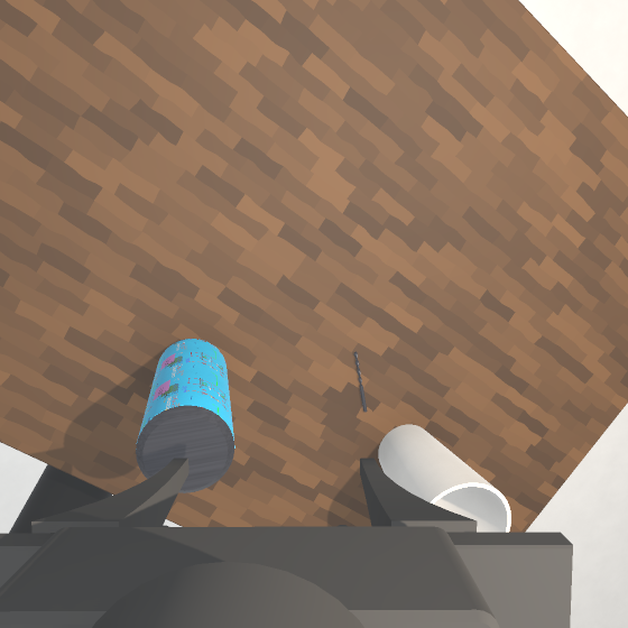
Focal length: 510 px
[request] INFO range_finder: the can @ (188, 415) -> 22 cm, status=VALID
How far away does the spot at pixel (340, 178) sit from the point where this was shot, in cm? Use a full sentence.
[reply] The spot at pixel (340, 178) has a depth from the camera of 31.5 centimeters.
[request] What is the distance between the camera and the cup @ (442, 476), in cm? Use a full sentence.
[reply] The cup @ (442, 476) sits 29.2 centimeters from the camera.
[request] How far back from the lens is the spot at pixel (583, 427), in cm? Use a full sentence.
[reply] The range from the camera to the spot at pixel (583, 427) is 40 centimeters.
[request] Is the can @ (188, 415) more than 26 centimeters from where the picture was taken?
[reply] No.
